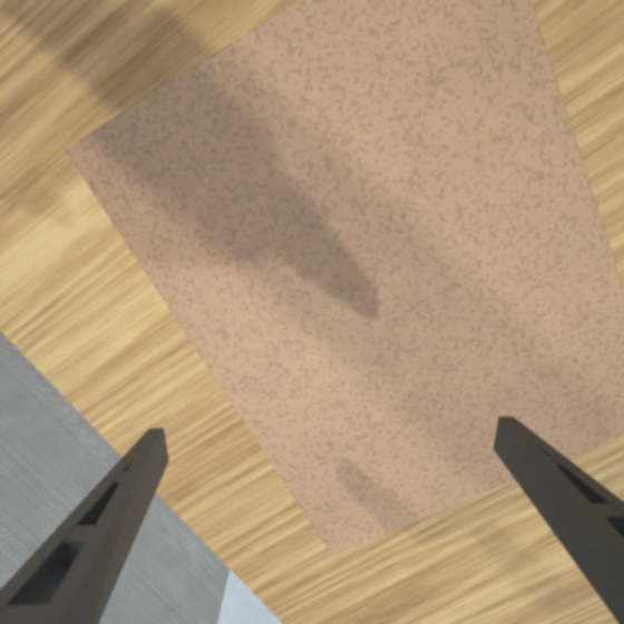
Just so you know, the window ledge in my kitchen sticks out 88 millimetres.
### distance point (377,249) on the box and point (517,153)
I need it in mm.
64 millimetres

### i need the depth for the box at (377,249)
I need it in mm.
158 millimetres

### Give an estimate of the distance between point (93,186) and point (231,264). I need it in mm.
61 millimetres

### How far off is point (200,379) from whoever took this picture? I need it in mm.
256 millimetres

